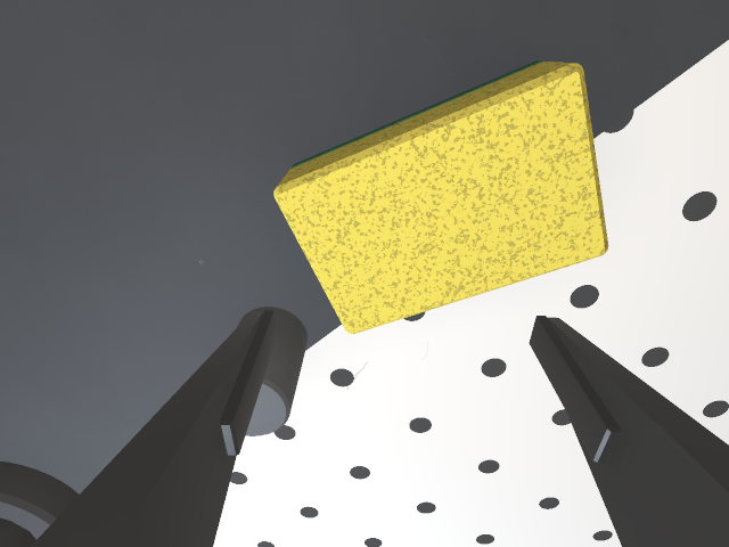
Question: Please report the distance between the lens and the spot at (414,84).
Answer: 0.137 metres

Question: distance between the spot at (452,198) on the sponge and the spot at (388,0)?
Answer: 0.065 metres

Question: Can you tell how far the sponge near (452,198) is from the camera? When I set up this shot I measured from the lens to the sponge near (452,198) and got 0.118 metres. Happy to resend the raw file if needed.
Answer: 0.118 metres

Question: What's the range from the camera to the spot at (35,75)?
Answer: 0.133 metres

